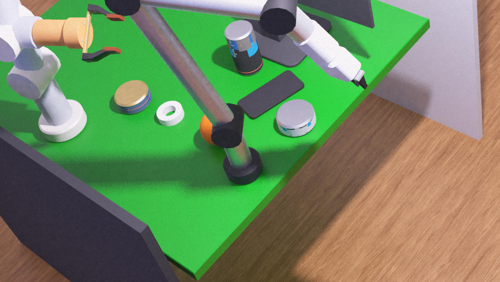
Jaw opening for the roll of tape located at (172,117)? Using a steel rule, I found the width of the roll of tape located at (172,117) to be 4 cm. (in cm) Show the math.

Actual size = 4.0 cm (from the question)
There's nothing to calculate: the width is 4.0 cm.
